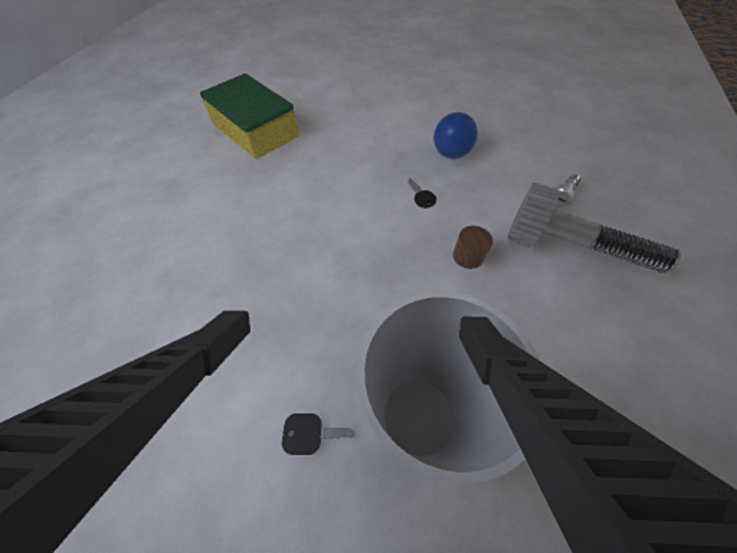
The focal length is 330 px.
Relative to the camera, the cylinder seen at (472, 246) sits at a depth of 247 millimetres.
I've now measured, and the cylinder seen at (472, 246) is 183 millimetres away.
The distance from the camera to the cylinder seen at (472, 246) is 183 millimetres.
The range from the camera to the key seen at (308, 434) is 146 millimetres.
